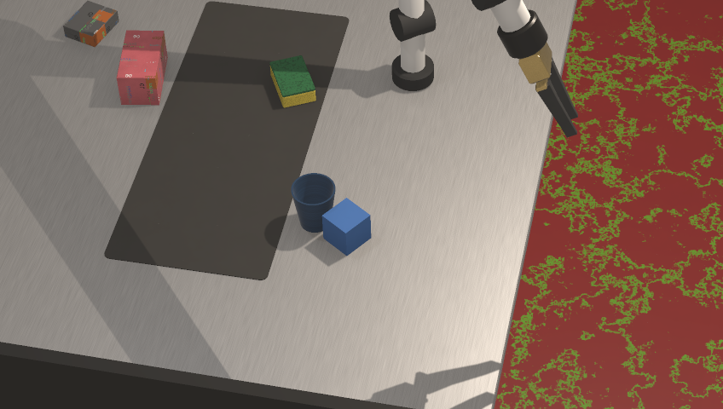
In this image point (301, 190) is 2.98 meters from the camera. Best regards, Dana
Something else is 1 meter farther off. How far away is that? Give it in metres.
3.98 meters.
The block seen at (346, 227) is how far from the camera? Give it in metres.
Approximately 2.92 meters.
